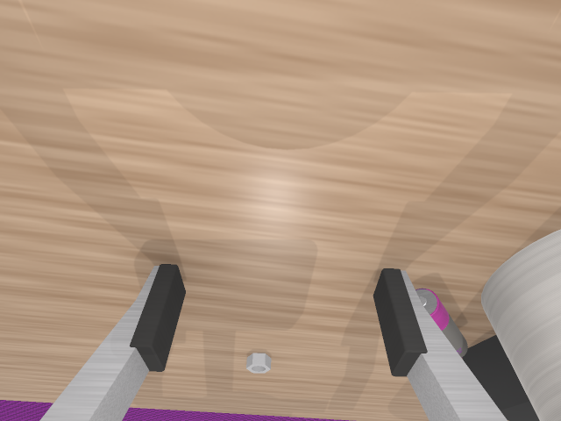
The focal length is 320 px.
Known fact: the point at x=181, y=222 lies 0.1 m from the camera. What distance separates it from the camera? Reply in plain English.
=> 0.1 m from the camera.
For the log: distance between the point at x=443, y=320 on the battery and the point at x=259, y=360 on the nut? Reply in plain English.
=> It comes to 0.087 m.
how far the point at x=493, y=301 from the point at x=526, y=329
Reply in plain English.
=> It comes to 0.016 m.
